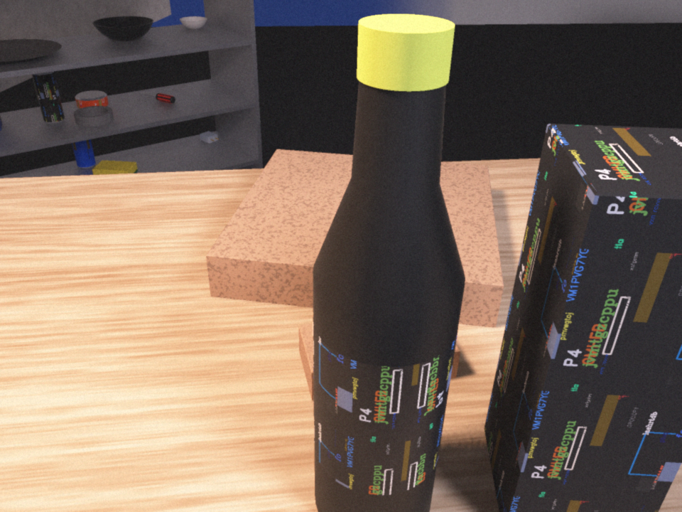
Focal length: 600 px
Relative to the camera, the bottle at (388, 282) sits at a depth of 0.208 m.
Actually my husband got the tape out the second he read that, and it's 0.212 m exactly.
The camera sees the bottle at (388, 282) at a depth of 0.212 m.
